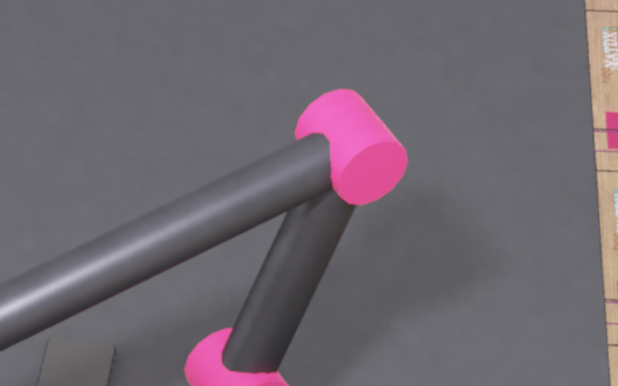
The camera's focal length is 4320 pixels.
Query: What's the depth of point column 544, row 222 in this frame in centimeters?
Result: 493 cm
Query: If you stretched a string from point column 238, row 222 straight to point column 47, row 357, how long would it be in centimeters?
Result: 49 cm
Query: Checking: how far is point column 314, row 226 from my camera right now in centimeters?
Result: 439 cm
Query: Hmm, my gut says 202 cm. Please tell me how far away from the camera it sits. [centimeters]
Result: 439 cm
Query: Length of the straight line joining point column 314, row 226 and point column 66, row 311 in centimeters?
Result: 29 cm
